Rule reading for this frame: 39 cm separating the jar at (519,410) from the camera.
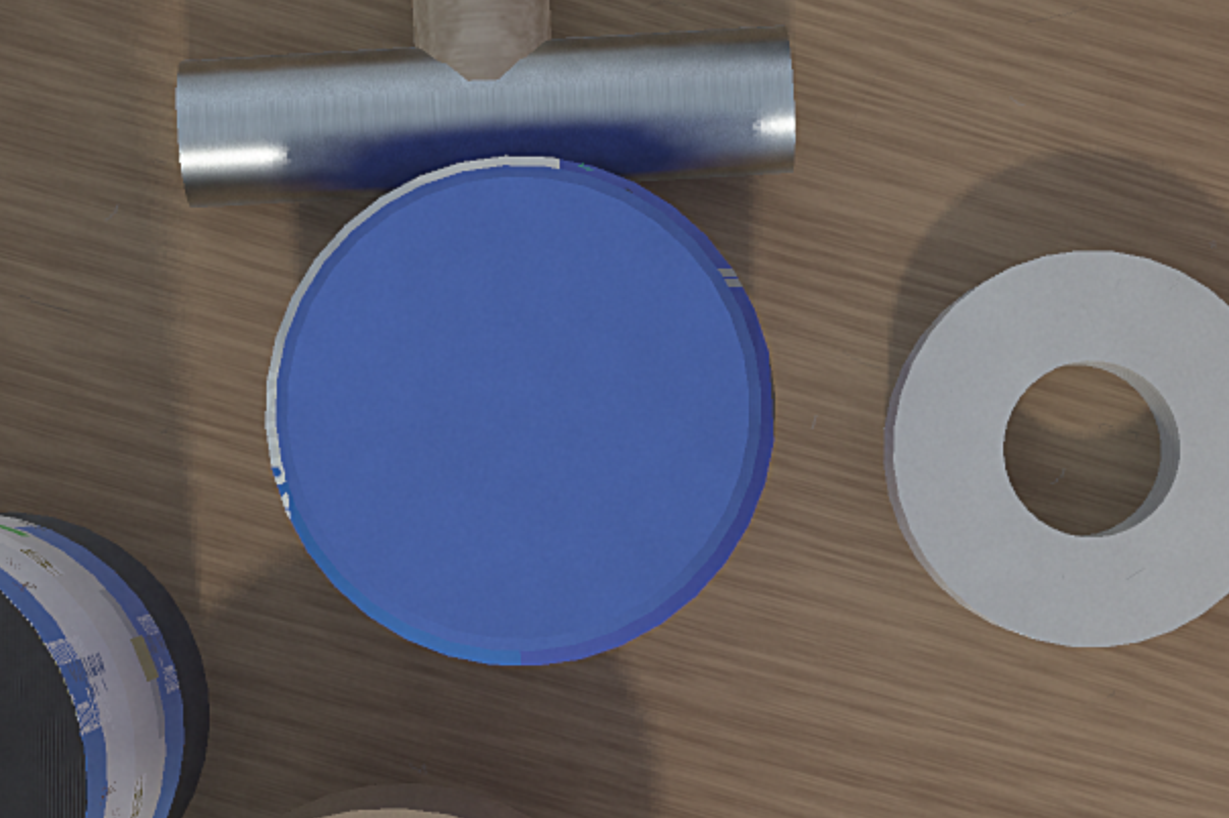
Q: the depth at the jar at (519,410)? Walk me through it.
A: Distance from the camera ≈ 39.0 cm (given)
Answer: 39.0 cm
